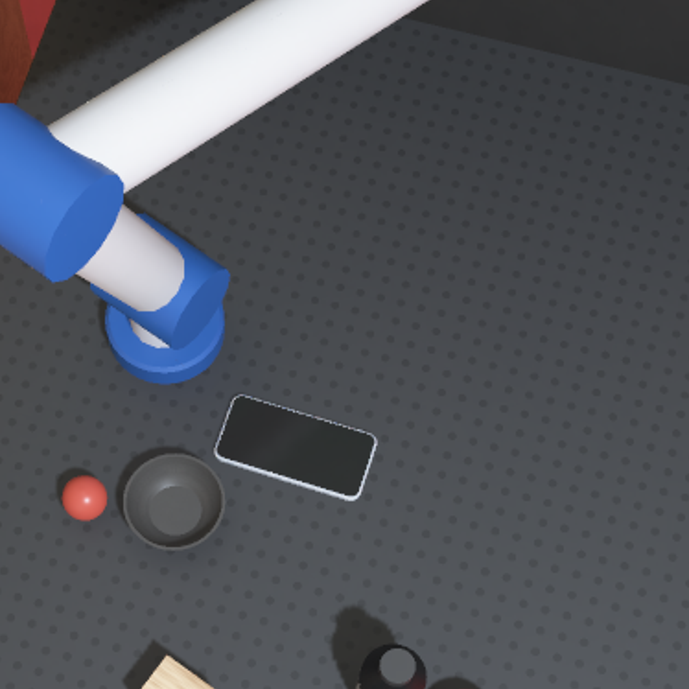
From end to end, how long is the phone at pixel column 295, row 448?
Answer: approximately 0.14m
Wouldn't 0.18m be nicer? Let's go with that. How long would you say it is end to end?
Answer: approximately 0.14m
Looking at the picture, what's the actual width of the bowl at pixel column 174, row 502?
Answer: approximately 0.09m
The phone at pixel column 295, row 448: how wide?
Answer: approximately 0.07m
